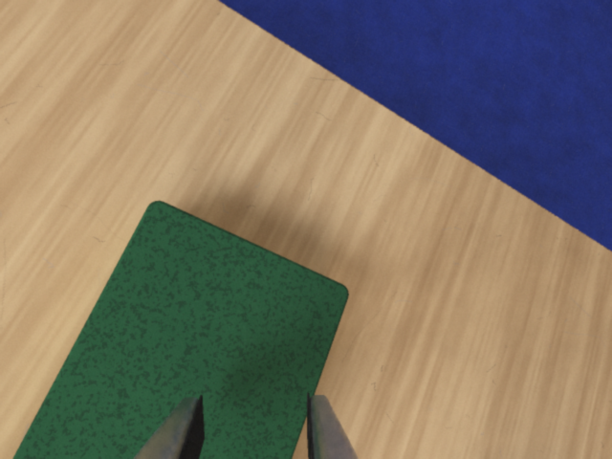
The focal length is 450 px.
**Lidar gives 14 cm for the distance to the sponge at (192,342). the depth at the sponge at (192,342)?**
14 cm

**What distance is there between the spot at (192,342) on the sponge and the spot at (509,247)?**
about 16.1 cm

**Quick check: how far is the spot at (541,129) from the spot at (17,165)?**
about 121.4 cm

